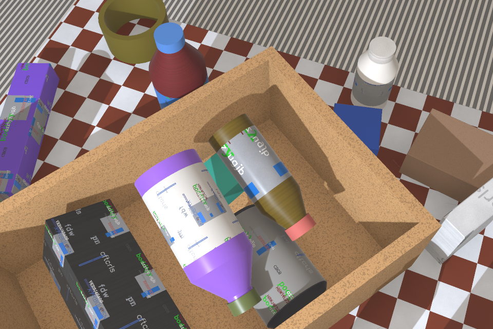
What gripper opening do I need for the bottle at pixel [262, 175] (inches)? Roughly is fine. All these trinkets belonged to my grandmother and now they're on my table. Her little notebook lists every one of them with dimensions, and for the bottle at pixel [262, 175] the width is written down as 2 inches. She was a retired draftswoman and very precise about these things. 2 inches
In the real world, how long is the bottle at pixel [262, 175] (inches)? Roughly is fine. 6 inches
